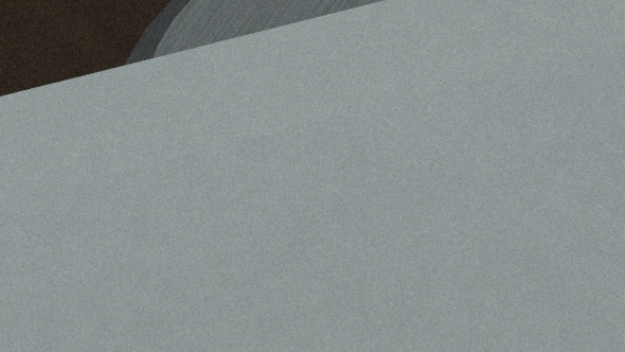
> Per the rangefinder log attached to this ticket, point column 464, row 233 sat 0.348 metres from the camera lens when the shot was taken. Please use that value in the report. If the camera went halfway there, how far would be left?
0.174 metres
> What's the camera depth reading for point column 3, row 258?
~0.324 metres
